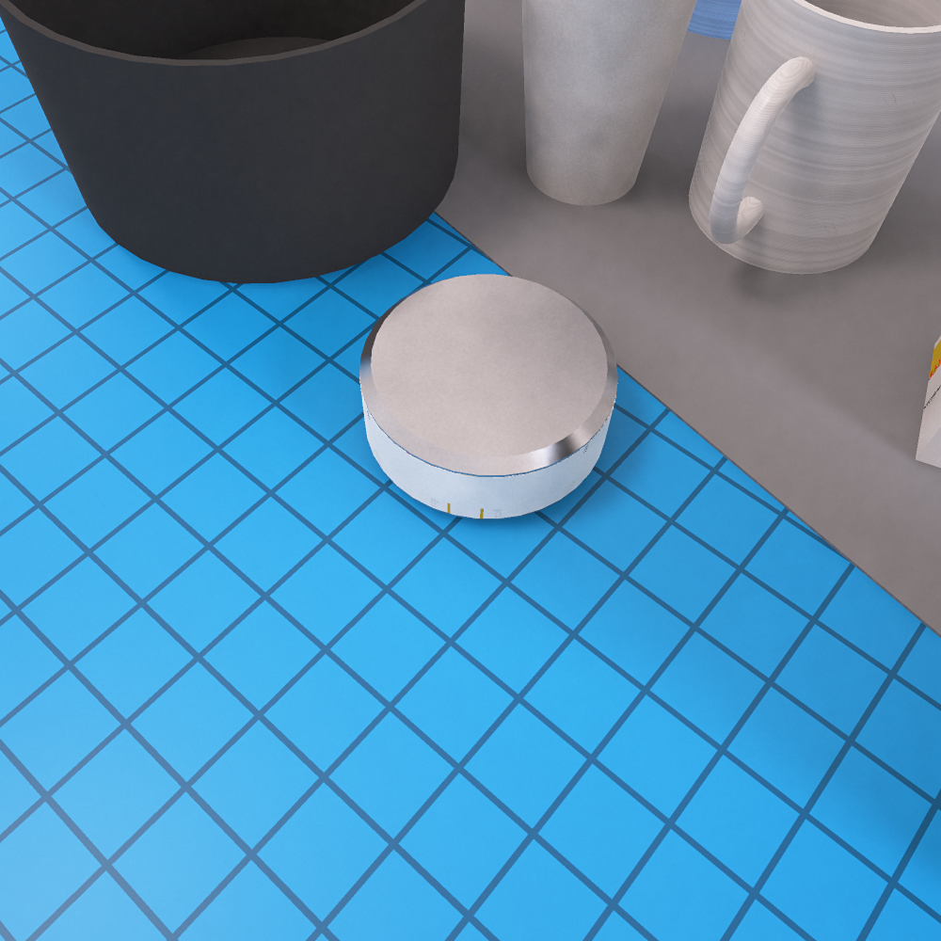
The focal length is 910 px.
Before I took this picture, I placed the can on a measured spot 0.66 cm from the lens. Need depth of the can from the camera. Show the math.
0.66 cm can't be right, so I'll go by the picture.
True span ~ 8.1 cm
Edge pixels: (361, 396), (615, 396)
Apparent span = 615 - 361 = 254 px
Depth = focal length * true span / apparent span = 910 * 8.1 / 254 = 29.0 cm
